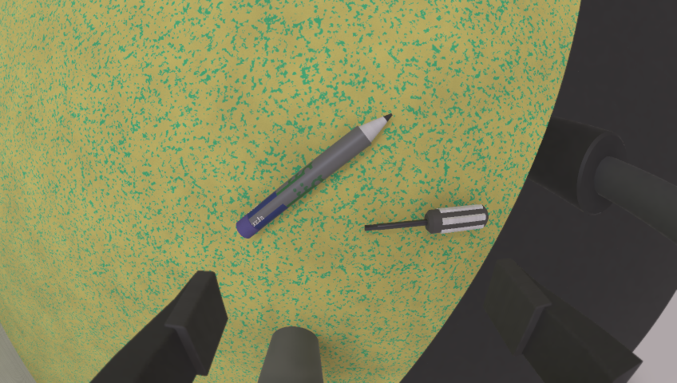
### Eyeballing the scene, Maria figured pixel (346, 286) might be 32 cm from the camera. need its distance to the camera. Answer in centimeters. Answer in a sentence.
The depth is 26.2 cm.

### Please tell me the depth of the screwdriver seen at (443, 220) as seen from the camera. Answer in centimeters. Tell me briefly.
Roughly 21.9 cm.

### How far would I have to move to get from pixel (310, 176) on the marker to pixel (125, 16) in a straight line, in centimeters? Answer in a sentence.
That's roughly 20.7 cm.

